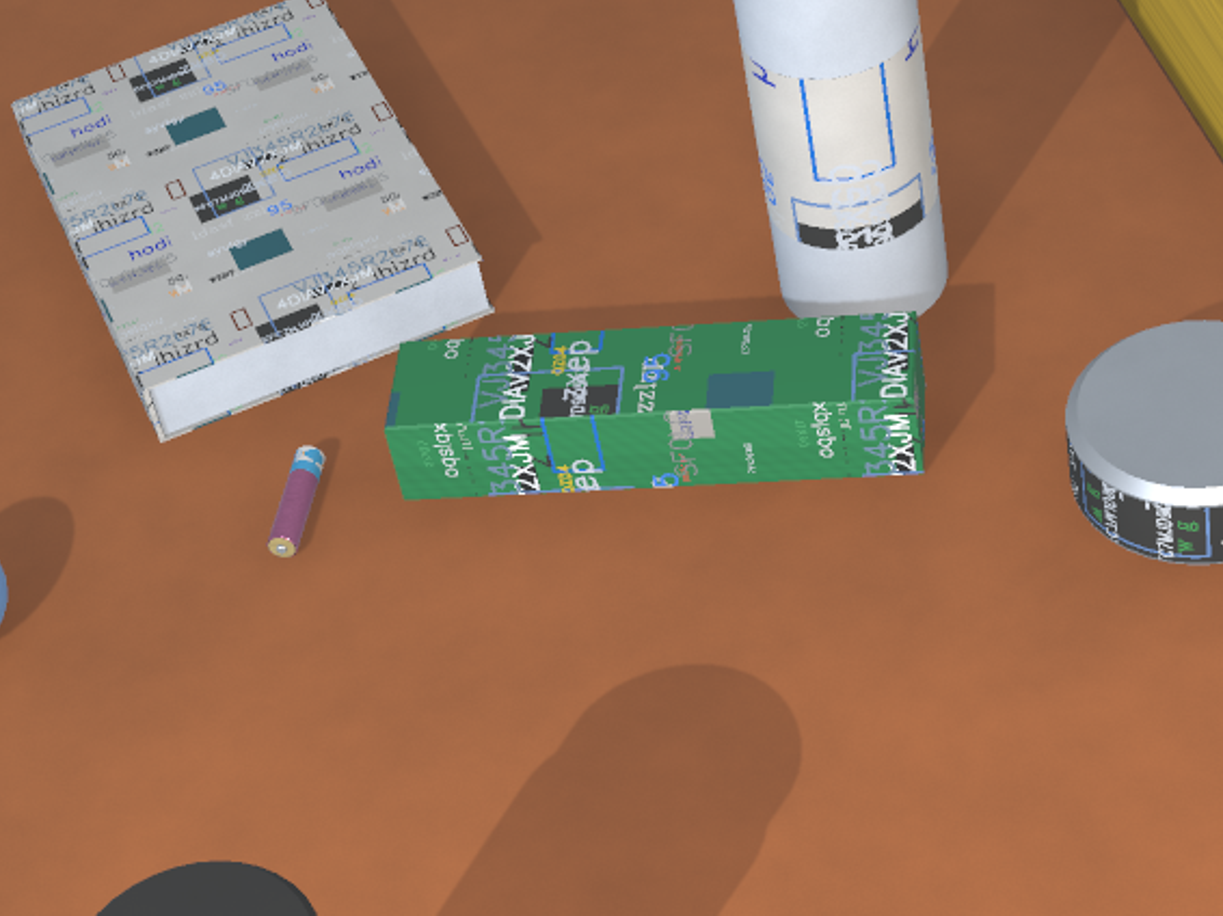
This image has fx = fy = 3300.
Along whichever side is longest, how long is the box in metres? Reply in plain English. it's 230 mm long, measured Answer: That's given as 0.23m.
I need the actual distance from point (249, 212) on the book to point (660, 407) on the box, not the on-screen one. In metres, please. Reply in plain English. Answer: It comes to 0.263m.
